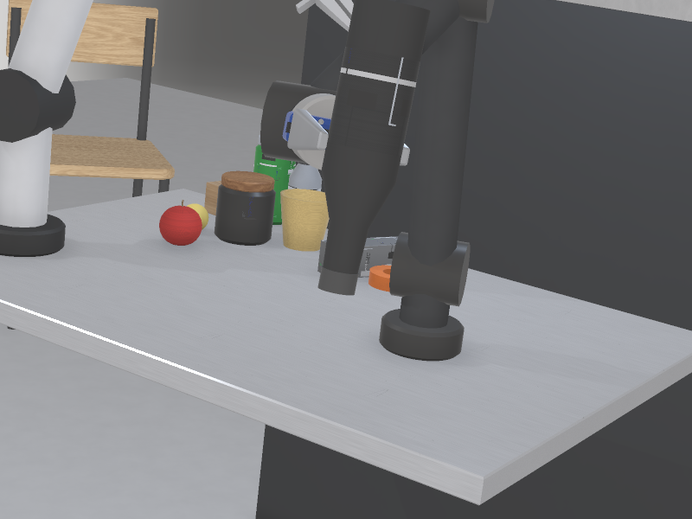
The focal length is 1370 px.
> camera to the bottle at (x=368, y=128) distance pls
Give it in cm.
around 105.3 centimetres
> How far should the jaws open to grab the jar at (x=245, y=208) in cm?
around 8.4 centimetres
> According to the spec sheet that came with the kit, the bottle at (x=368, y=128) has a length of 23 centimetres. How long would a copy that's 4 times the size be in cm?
92 centimetres
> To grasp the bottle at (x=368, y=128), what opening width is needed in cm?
around 5.8 centimetres
